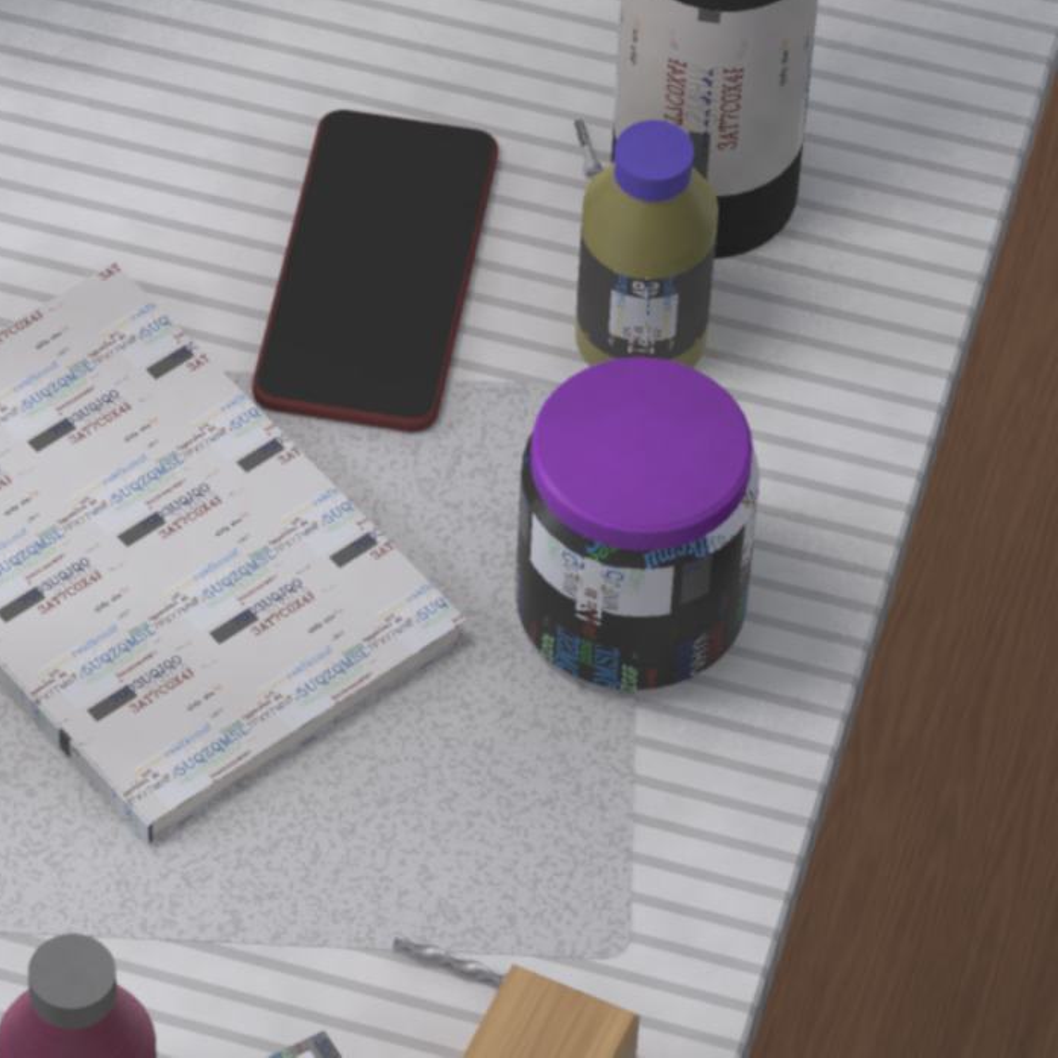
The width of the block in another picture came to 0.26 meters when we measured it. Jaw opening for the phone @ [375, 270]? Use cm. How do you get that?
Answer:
Distance from the camera ≈ 245.8 cm
Edge pixels: (286, 249), (466, 291)
Size in pixels = √((466 − 286)² + (291 − 249)²) = 185 px
Focal length ≈ 6170 px
Real size = distance from the camera × size in pixels / focal length = 245.8 × 185 / 6170 = 7.4 cm
